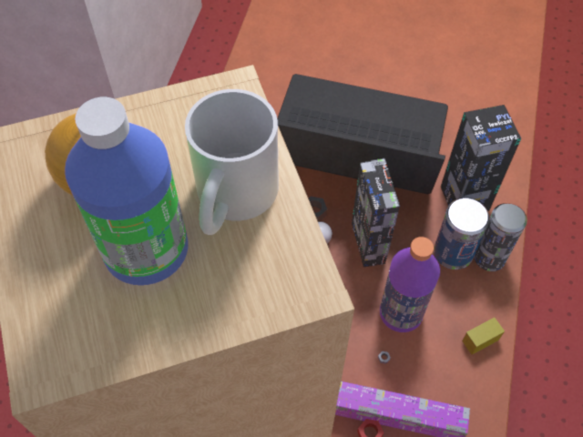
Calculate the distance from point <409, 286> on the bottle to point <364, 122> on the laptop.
0.429 m or so.
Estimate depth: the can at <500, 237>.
Roughly 1.105 m.
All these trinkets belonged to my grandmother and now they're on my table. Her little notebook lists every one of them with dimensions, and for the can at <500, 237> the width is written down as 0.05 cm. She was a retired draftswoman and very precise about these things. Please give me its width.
0.05 cm can't be right. It looks like about 0.05 m.
